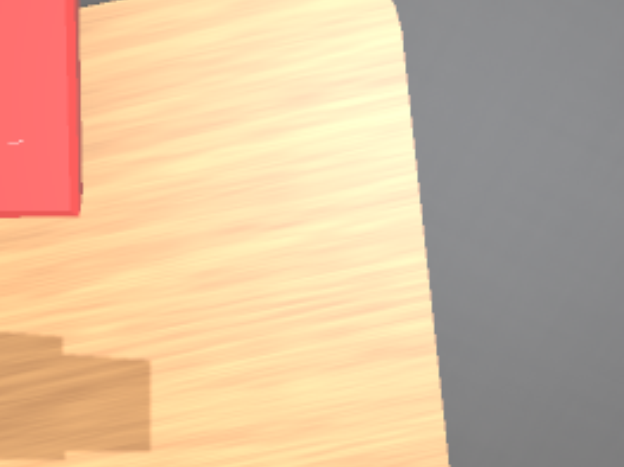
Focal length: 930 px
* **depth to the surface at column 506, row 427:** 0.174 m.
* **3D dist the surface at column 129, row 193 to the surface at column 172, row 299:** 0.02 m.
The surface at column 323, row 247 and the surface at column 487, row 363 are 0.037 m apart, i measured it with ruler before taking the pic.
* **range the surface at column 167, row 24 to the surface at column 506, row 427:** 0.092 m.
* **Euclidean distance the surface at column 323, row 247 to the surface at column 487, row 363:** 0.037 m.
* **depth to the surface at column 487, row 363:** 0.168 m.
